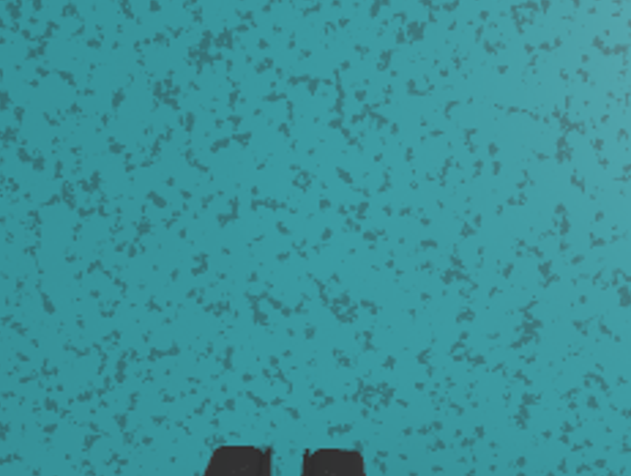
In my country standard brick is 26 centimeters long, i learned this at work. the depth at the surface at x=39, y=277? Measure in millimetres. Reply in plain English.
Depth: 186 millimetres.

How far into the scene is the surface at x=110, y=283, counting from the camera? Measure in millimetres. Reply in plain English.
Maybe 184 millimetres.

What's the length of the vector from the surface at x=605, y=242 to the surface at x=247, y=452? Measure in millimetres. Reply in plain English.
Approximately 95 millimetres.

